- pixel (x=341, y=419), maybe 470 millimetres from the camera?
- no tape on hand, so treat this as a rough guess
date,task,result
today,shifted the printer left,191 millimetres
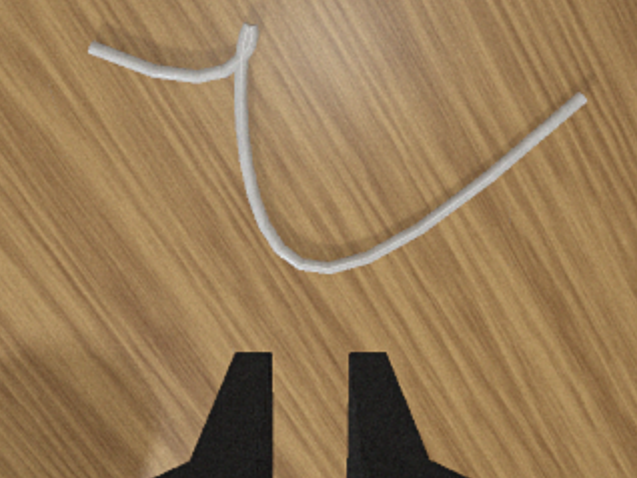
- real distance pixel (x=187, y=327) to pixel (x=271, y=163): 100 millimetres.
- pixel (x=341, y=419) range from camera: 381 millimetres.
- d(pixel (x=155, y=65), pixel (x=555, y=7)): 188 millimetres.
